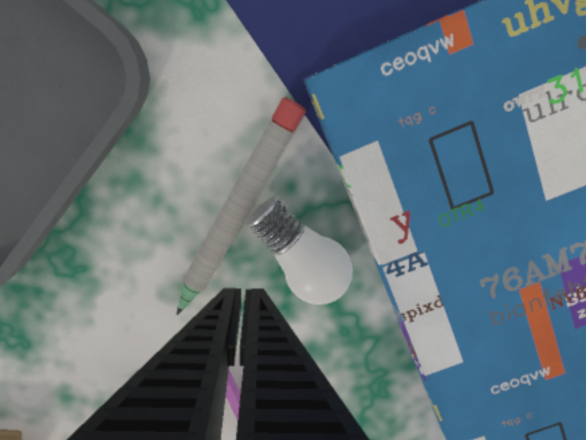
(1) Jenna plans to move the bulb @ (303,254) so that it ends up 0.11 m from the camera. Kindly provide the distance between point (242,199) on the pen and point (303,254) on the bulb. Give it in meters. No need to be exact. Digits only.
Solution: 0.03
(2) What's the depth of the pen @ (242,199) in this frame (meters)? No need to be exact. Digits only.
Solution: 0.17
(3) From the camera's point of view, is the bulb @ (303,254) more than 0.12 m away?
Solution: Yes
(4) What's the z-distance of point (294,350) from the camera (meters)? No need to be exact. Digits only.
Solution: 0.09
